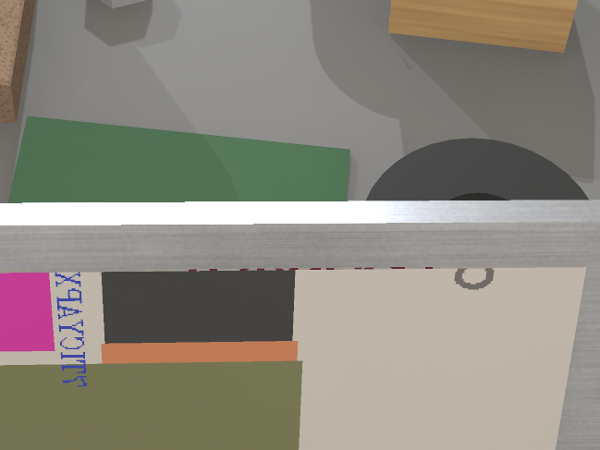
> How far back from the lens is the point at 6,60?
about 529mm
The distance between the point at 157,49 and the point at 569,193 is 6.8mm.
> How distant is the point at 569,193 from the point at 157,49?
6.8mm can't be right. It looks like about 139mm.
